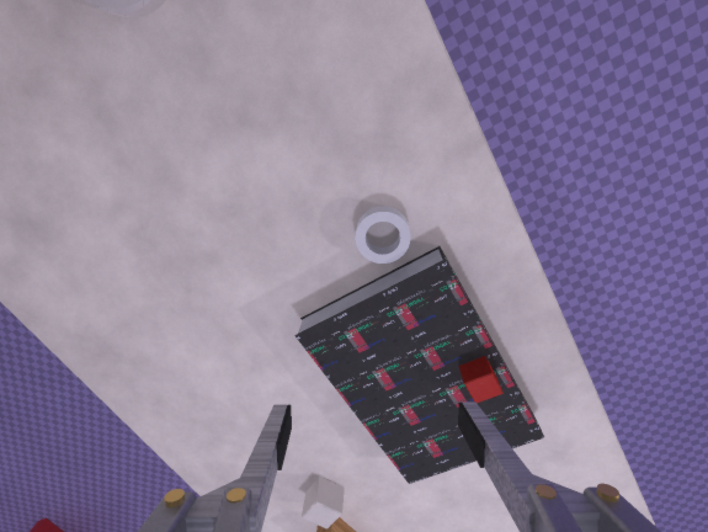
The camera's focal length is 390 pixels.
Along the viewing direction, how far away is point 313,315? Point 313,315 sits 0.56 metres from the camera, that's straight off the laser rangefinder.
The answer is 0.56 metres.
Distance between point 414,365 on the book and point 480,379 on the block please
I get 0.088 metres.
